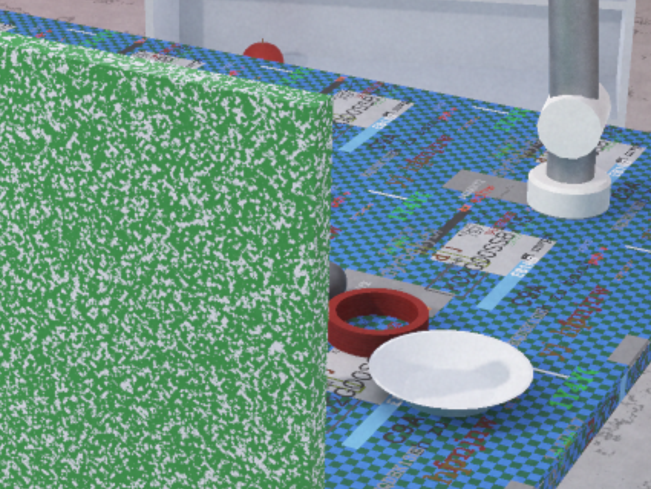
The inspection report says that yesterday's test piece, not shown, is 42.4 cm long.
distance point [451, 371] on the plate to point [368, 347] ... 7.9 cm
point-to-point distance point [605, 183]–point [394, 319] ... 34.2 cm
